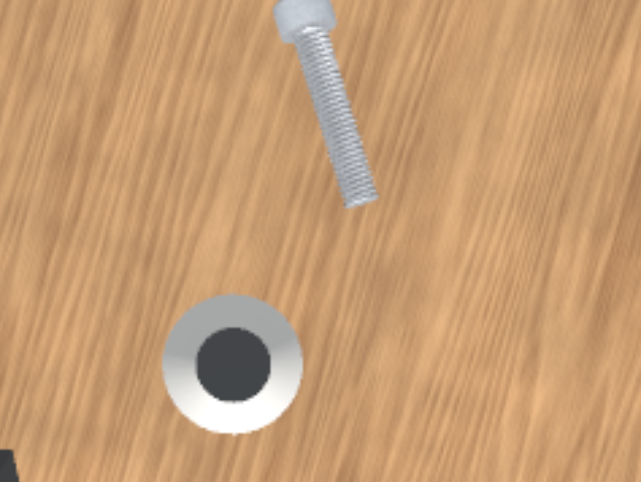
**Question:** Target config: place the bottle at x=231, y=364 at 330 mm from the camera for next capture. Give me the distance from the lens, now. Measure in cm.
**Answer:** 39.2

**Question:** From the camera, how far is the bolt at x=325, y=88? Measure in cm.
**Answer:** 52.7

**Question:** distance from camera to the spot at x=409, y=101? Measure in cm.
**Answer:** 55.6

